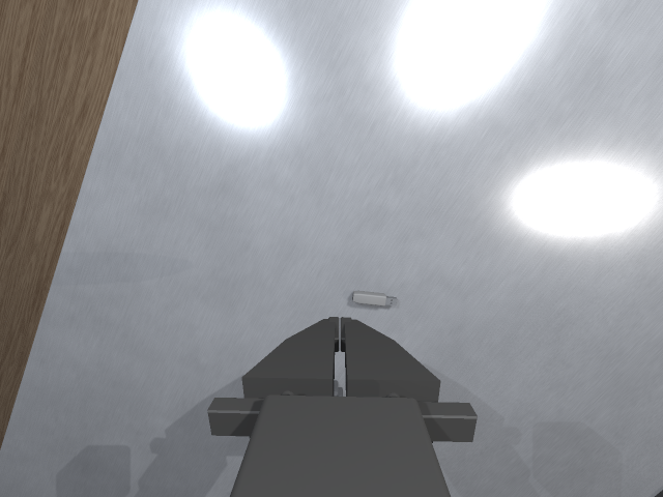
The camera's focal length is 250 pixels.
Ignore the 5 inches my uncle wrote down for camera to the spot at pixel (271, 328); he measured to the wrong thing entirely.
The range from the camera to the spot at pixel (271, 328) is 11 inches.
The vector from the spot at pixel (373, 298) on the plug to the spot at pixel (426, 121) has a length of 7 inches.
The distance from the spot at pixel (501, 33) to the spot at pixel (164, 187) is 13 inches.
